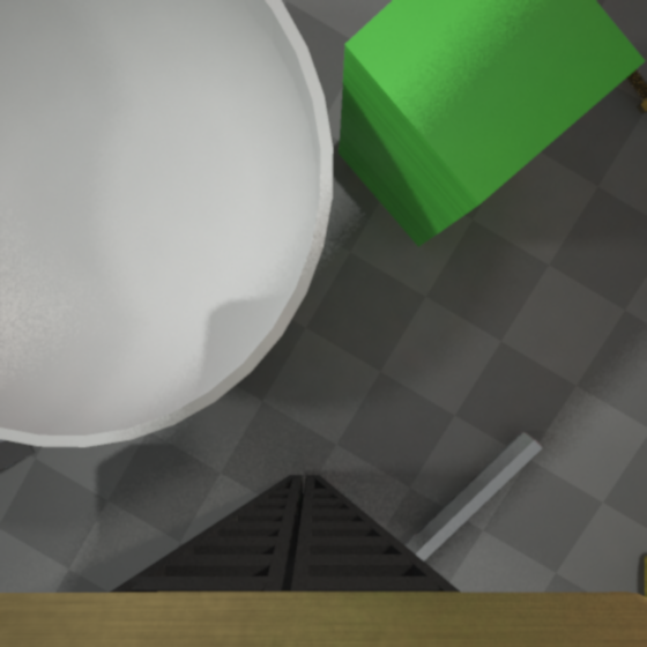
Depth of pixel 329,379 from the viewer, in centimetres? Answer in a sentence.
The depth of pixel 329,379 is 11.7 centimetres.
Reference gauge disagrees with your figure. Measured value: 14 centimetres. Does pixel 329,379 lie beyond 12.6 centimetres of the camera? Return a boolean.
true
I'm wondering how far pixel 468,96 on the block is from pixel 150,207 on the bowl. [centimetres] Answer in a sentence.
As the crow flies, pixel 150,207 on the bowl to pixel 468,96 on the block is 12.7 centimetres.
